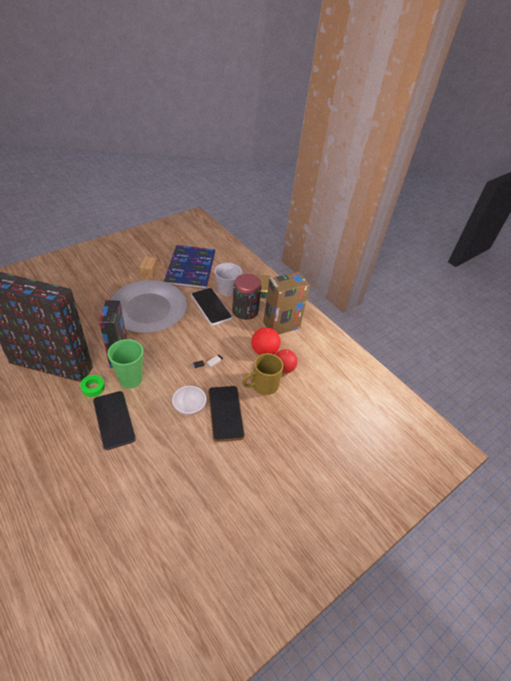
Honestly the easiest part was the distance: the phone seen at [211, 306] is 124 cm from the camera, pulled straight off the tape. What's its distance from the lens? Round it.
124 cm

